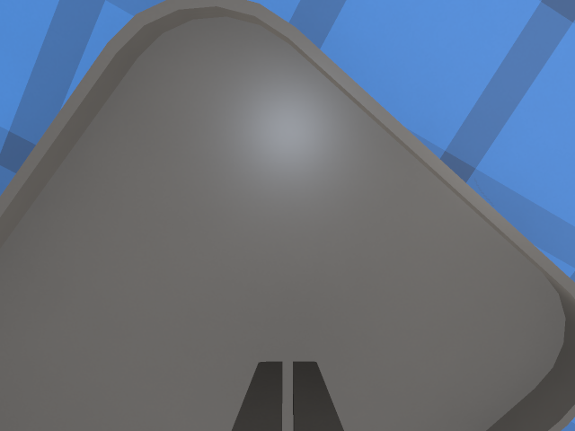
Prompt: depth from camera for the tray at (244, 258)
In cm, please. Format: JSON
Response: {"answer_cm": 13.1}

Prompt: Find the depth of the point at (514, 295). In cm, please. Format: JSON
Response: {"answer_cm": 13.2}

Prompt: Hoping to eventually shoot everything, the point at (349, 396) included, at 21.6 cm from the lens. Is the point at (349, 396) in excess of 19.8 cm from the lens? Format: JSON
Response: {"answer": false}

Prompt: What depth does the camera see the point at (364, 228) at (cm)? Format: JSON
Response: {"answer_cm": 12.8}

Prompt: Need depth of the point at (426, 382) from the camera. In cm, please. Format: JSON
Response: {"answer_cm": 14}

